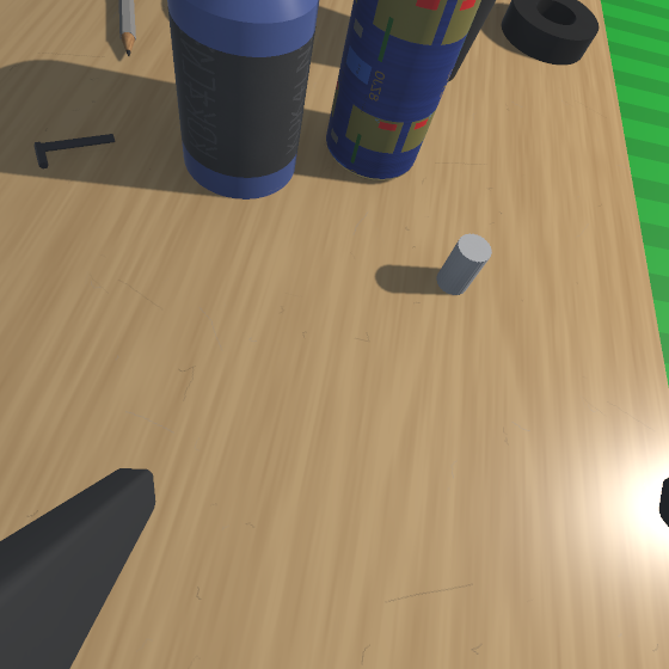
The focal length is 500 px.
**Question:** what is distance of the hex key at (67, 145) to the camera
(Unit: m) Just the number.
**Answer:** 0.25

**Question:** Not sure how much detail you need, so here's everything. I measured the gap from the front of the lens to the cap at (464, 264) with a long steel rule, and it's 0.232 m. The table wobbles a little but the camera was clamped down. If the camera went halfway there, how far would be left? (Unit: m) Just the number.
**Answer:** 0.116

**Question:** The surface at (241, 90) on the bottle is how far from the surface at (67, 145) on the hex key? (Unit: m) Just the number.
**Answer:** 0.107

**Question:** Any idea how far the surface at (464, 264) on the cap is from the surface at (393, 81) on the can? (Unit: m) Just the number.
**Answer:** 0.088

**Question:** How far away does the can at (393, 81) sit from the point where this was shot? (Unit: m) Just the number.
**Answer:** 0.225

